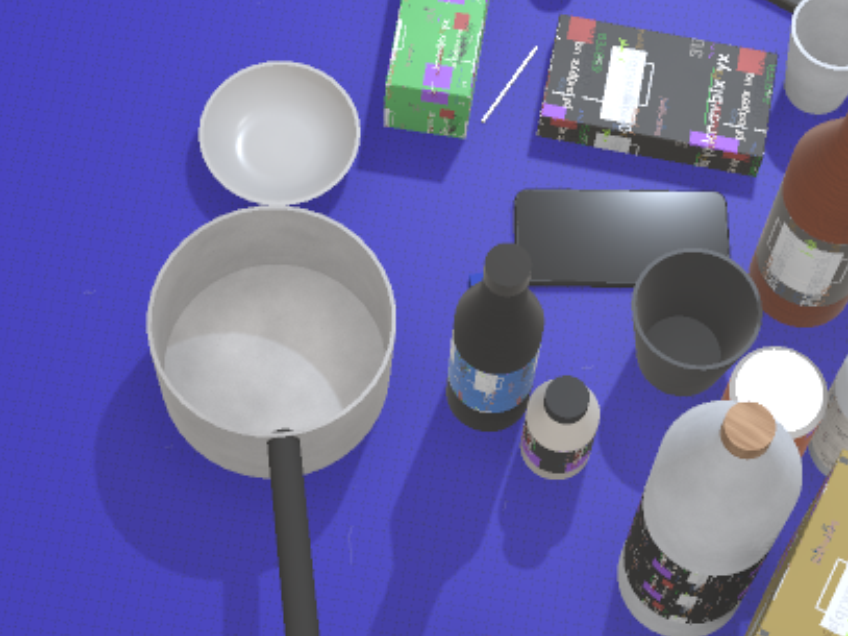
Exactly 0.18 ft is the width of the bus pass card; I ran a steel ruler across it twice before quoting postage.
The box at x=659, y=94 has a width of 0.3 ft.
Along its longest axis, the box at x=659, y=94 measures 0.5 ft.
